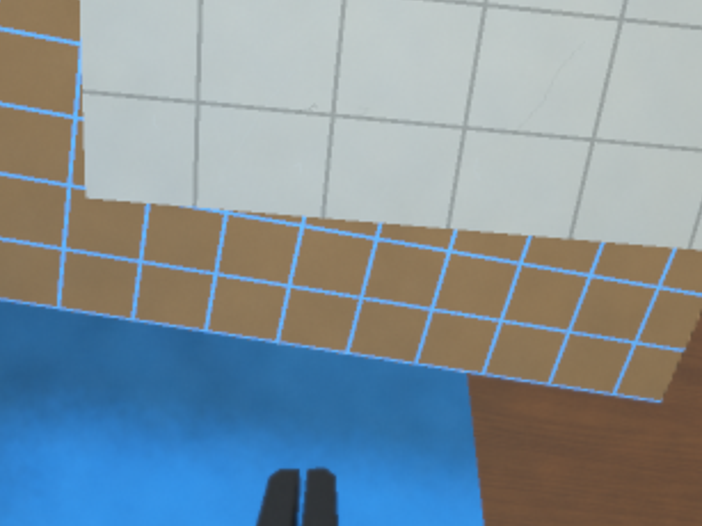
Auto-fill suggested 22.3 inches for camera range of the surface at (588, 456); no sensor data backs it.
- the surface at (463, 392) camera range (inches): 35.7
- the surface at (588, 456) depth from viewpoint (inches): 53.5
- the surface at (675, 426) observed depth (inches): 52.3
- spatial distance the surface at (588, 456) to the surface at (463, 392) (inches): 20.3
